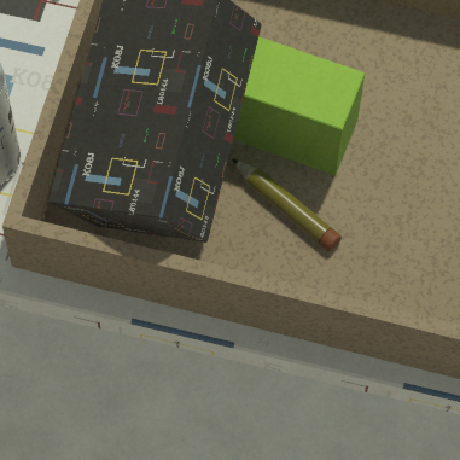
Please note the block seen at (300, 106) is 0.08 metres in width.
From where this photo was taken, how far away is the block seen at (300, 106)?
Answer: 1.27 metres
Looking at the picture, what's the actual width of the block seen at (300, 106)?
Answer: 0.08 metres
